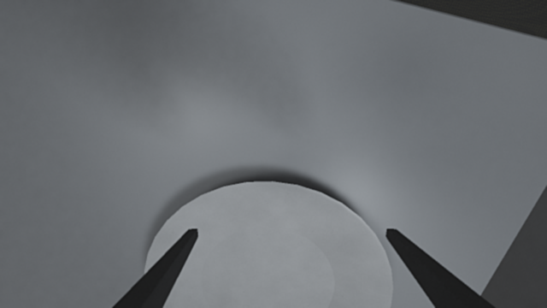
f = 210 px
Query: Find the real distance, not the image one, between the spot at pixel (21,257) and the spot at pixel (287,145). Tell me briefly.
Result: Roughly 29.2cm in a straight line.
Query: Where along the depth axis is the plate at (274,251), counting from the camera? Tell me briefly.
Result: The plate at (274,251) sits about 19.7cm away.
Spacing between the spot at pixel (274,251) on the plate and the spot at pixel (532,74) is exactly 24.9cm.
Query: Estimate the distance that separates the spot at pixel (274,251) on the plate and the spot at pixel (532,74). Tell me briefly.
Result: 24.9cm
